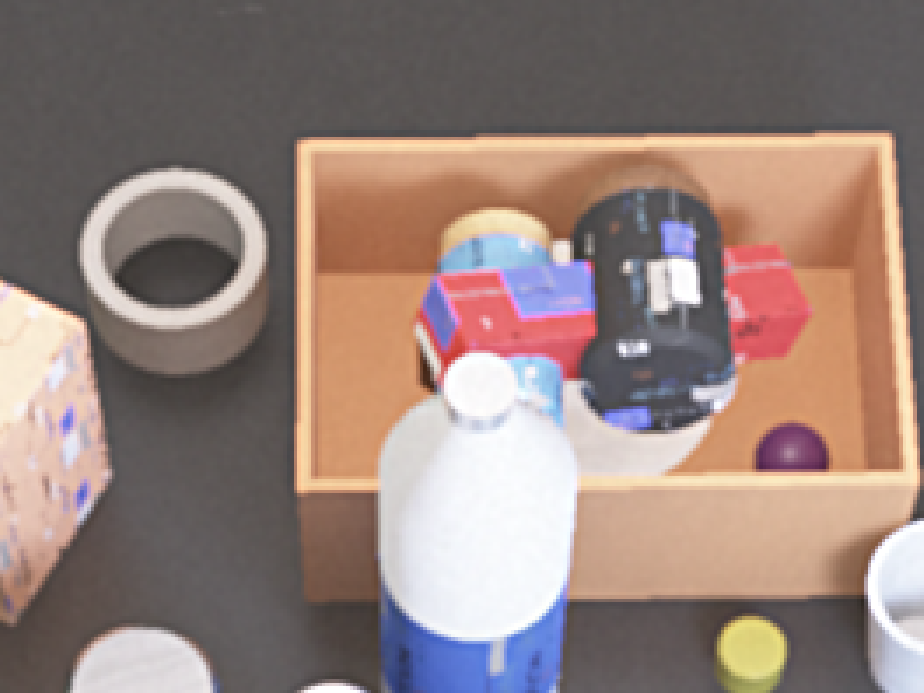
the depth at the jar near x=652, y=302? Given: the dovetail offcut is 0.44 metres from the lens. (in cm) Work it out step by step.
Physical span ≈ 13.6 cm
Edge pixels: (644, 165), (660, 431)
Span in the image = √((660 − 644)² + (431 − 165)²) = 266 px
Focal length ≈ 3310 px
Distance from the camera = focal length × physical span / span in the image = 3310 × 13.6 / 266 = 169.2 cm
